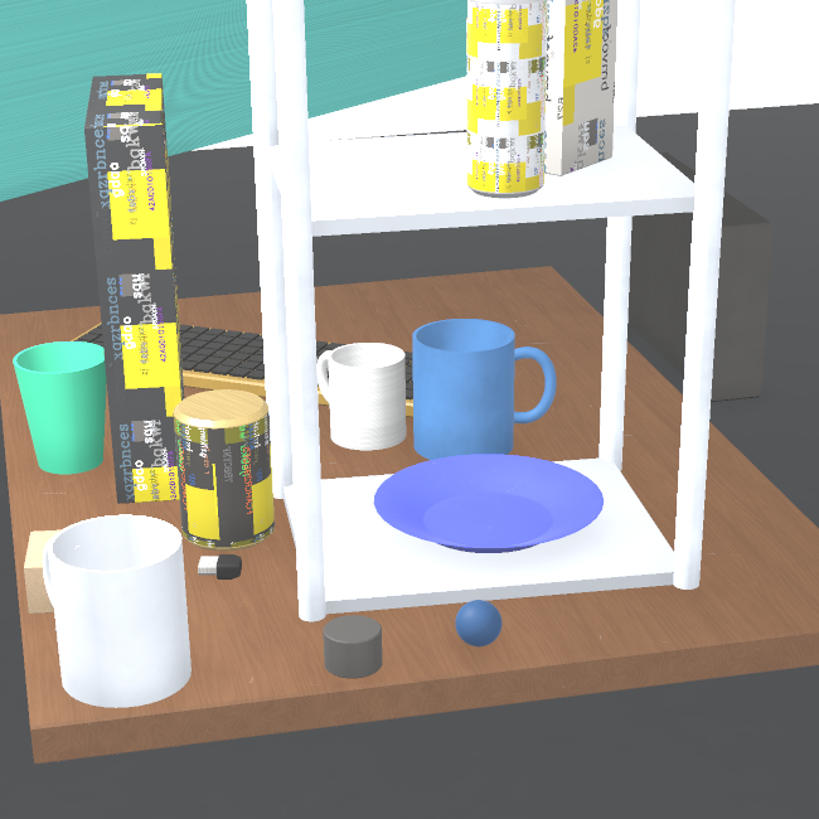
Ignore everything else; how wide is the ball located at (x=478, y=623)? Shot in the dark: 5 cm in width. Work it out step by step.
Depth ≈ 130.0 cm
Endpoints: (462, 639), (495, 606)
Apparent size = √((495 − 462)² + (639 − 606)²) = 47 px
Focal length ≈ 1870 px
Physical size = depth × apparent size ÷ focal length = 130.0 × 47 ÷ 1870 = 3.3 cm
